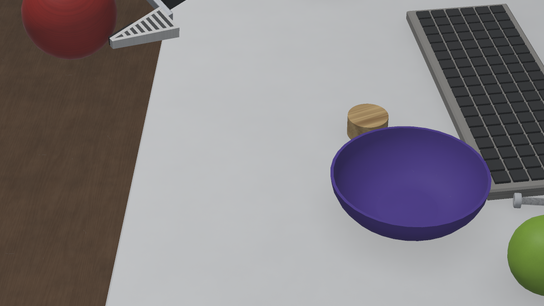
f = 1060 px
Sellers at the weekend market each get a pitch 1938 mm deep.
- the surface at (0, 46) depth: 2566 mm
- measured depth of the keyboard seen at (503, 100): 1172 mm
